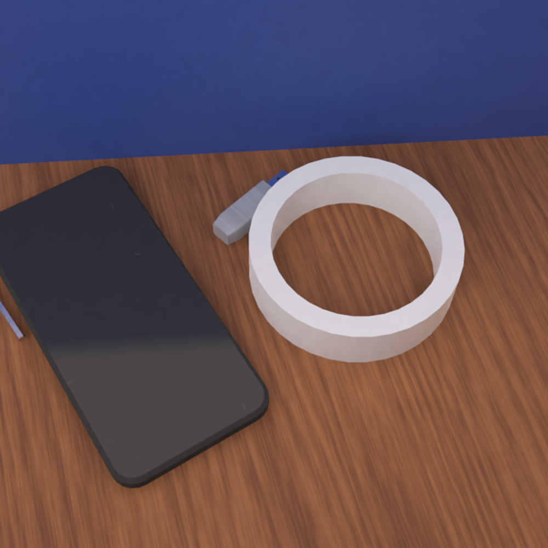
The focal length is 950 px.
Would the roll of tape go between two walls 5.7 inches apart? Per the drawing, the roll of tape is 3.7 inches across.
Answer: yes
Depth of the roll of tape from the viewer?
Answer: 17.7 inches
